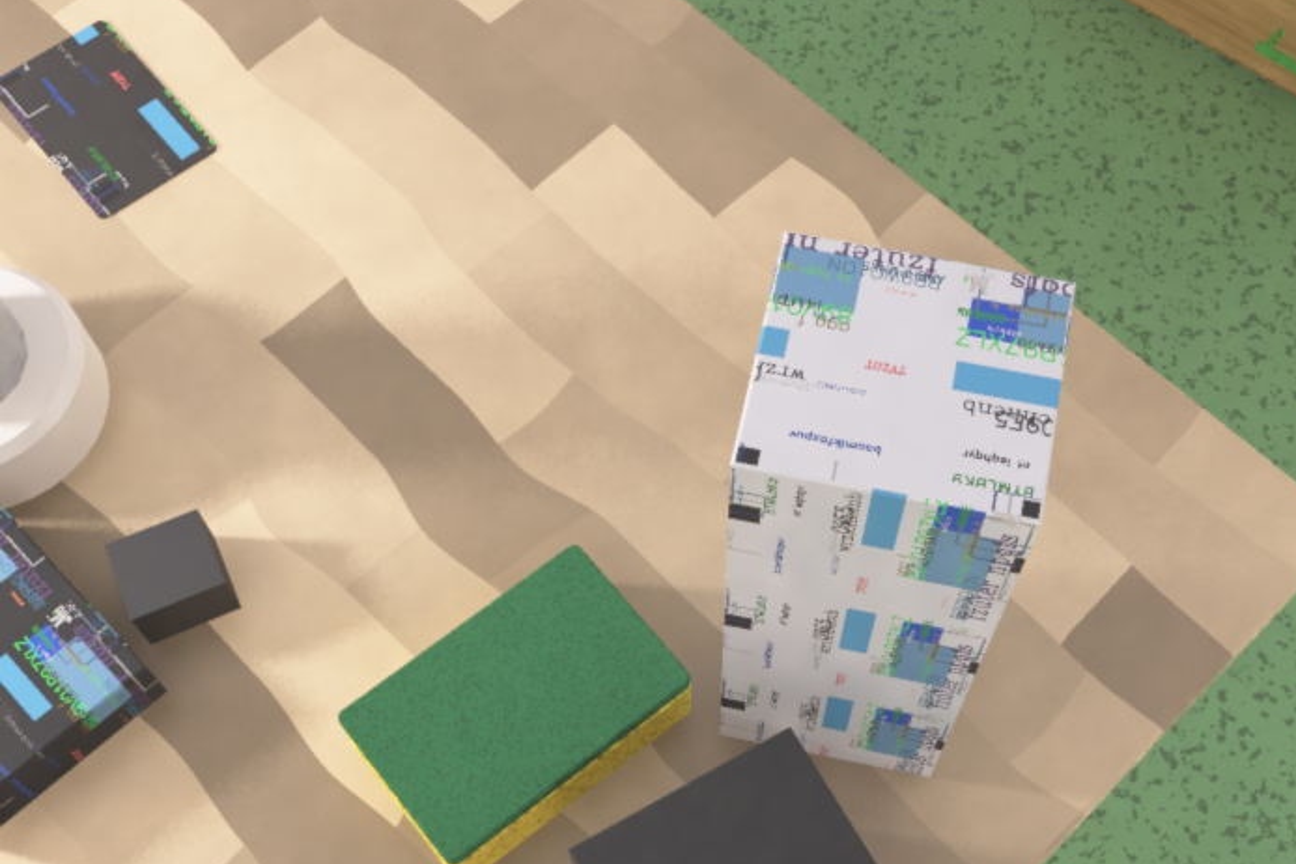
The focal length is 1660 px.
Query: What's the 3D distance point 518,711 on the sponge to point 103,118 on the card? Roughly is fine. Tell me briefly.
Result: About 32 cm.
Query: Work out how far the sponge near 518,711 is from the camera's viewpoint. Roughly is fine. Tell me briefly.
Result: About 53 cm.
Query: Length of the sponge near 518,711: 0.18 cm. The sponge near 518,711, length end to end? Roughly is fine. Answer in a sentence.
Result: That 0.18 cm doesn't fit this picture. I'd estimate 10 cm.
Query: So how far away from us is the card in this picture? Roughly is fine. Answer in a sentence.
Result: The depth is 66 cm.
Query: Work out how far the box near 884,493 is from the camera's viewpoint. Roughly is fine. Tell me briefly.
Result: Roughly 38 cm from the viewpoint.
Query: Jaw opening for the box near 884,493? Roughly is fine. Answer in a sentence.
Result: It's about 7 cm across.
